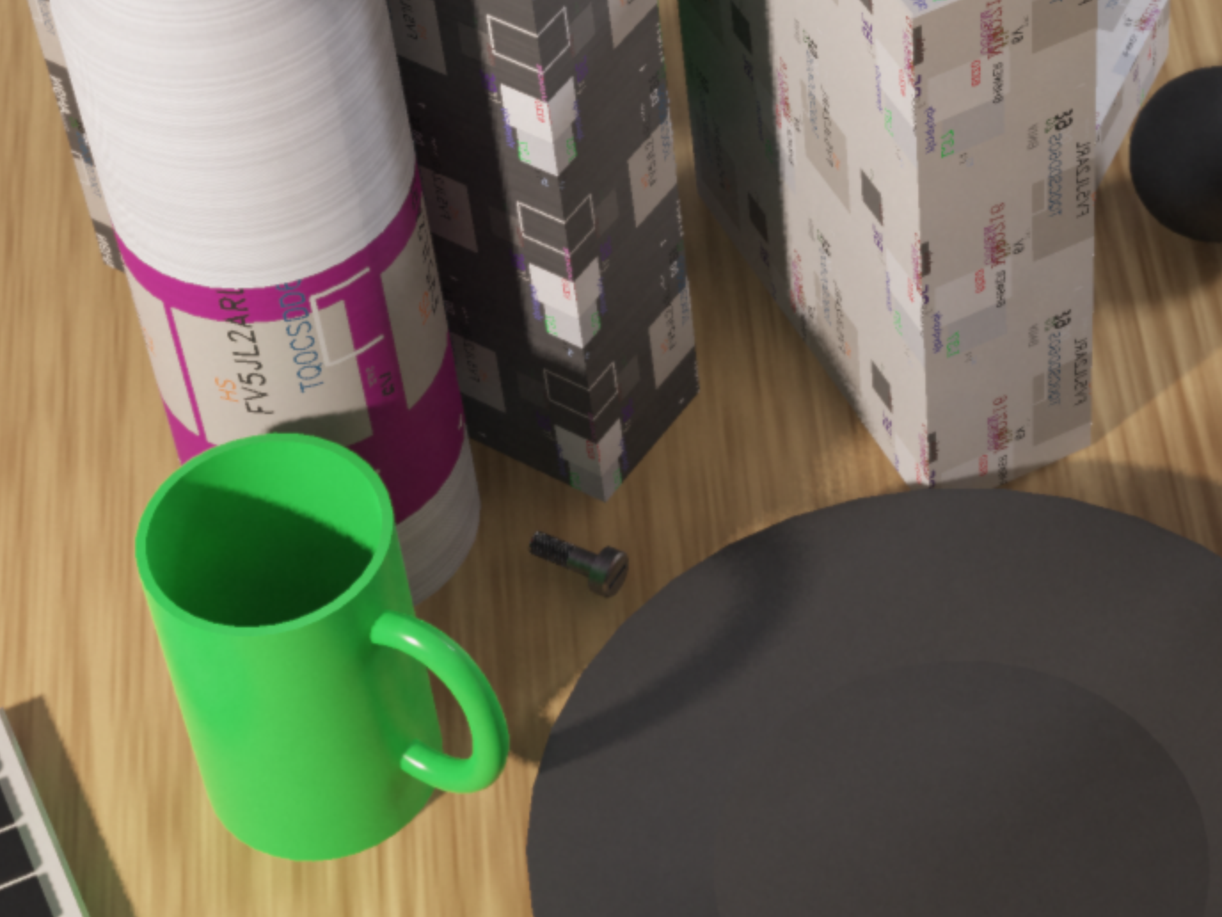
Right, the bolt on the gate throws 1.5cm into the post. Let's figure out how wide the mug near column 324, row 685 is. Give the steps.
Distance ≈ 100.9 cm
Edge pixels: (180, 705), (407, 588)
Apparent span = √((407 - 180)² + (705 - 588)²) = 255 px
Focal length ≈ 3610 px
Physical span = distance · apparent span / focal length = 100.9 · 255 / 3610 = 7.1 cm
